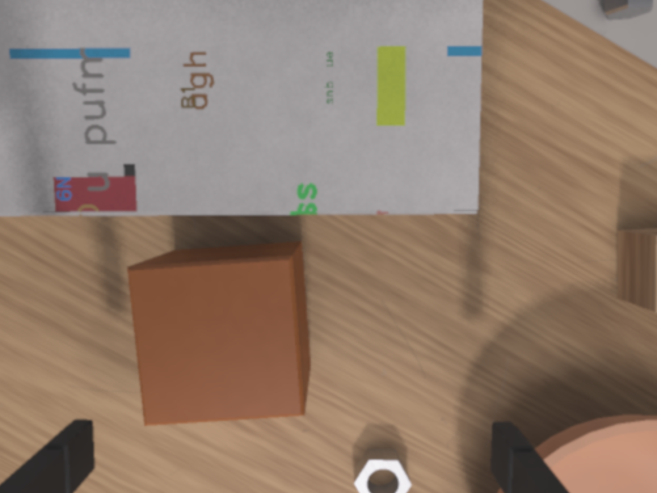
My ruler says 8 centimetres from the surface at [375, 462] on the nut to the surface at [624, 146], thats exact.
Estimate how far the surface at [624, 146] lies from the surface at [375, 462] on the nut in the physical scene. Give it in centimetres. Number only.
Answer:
8
